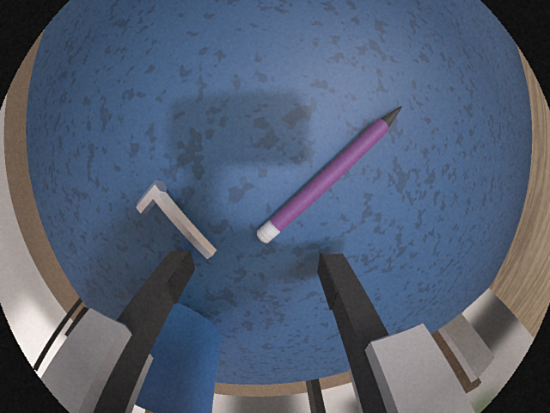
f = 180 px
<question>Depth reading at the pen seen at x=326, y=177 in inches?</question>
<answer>3.1 inches</answer>
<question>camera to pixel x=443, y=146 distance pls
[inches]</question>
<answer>3.2 inches</answer>
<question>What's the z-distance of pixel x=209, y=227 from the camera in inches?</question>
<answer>3.6 inches</answer>
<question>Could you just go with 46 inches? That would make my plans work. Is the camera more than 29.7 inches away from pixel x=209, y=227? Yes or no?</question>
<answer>No</answer>
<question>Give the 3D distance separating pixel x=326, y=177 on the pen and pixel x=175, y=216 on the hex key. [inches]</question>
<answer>2.9 inches</answer>
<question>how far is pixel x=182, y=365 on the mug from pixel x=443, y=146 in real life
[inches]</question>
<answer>8.9 inches</answer>
